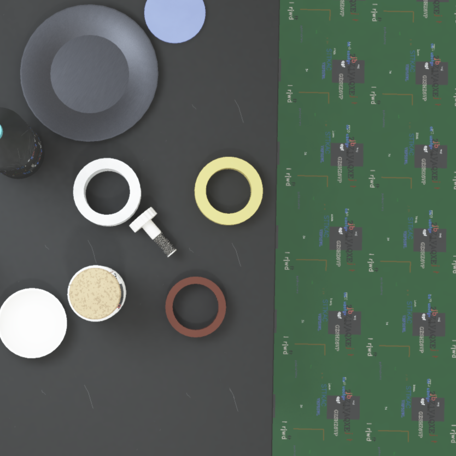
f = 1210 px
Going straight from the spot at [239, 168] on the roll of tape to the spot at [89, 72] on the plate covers 1 foot.
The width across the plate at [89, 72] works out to 0.8 feet.
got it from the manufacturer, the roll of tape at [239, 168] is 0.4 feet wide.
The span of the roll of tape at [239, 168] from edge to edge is 0.4 feet.
